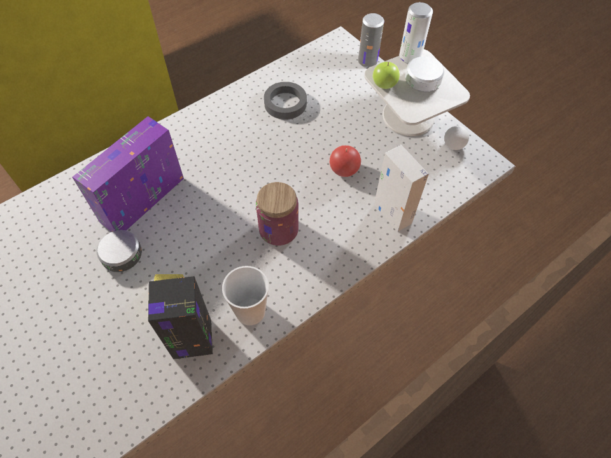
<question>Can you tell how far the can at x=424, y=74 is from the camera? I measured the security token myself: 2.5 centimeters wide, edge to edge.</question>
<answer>Approximately 119.5 centimeters.</answer>
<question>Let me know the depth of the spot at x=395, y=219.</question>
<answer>Approximately 112.6 centimeters.</answer>
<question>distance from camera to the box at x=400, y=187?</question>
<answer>Approximately 104.4 centimeters.</answer>
